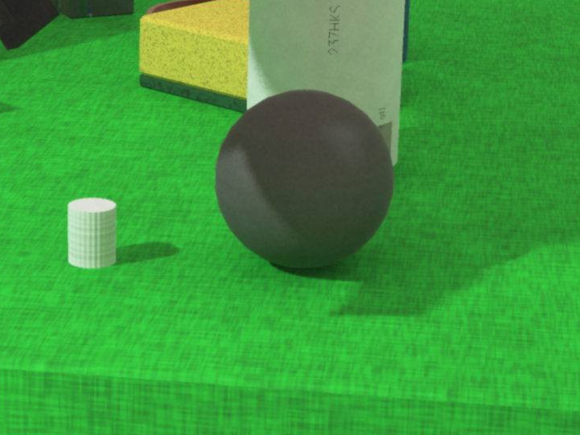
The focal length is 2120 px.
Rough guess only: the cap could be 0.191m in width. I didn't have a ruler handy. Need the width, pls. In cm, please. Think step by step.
Depth ≈ 79.5 cm
Edge pixels: (68, 233), (115, 233)
Apparent size = 115 - 68 = 47 px
Actual size = depth × apparent size / focal length = 79.5 × 47 / 2120 = 1.8 cm
